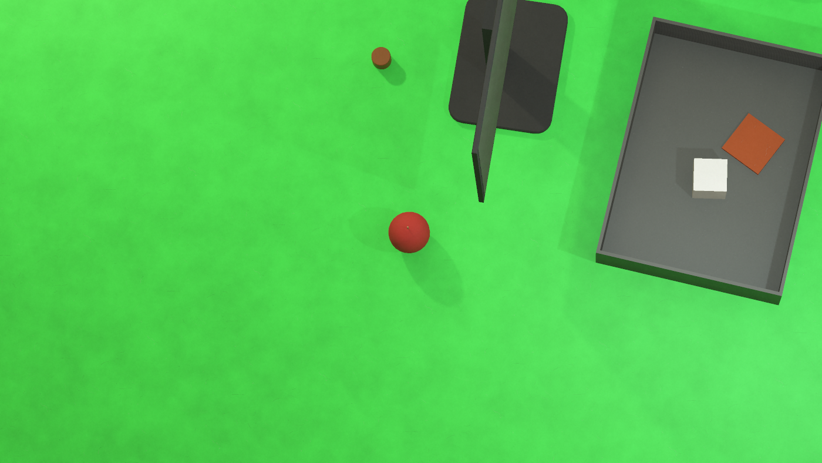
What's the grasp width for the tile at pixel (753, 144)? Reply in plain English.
Edge to edge, the tile at pixel (753, 144) spans 0.07 metres.
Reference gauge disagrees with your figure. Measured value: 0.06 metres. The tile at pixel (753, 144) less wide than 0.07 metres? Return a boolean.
True
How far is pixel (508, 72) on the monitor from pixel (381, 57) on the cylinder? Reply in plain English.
The straight-line distance between pixel (508, 72) on the monitor and pixel (381, 57) on the cylinder is 0.17 metres.
